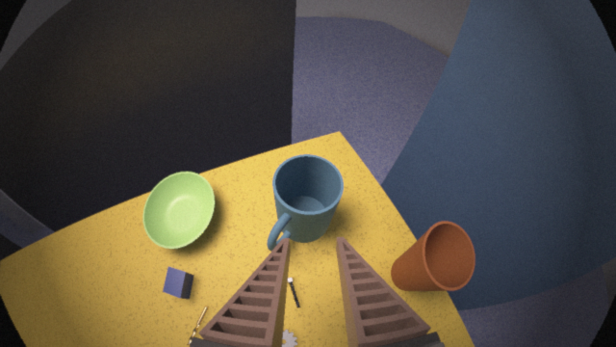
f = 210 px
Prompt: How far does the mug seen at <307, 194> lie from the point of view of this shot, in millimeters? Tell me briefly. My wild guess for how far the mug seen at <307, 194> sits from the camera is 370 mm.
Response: Maybe 305 mm.

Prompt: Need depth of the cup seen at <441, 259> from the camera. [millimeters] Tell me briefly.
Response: Somewhere near 216 mm.

